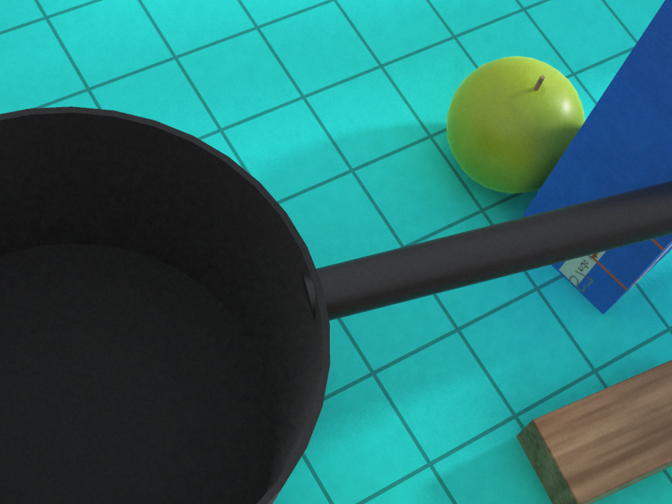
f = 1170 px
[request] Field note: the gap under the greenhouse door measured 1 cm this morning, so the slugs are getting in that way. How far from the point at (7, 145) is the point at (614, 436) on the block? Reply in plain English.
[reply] The Euclidean distance from the point at (614, 436) on the block to the point at (7, 145) measures 31 cm.
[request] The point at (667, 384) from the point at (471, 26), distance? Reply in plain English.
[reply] Straight-line distance, the point at (667, 384) to the point at (471, 26): 24.5 cm.
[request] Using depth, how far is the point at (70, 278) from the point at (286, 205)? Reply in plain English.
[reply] Between the point at (70, 278) and the point at (286, 205), the distance is 11.9 cm.
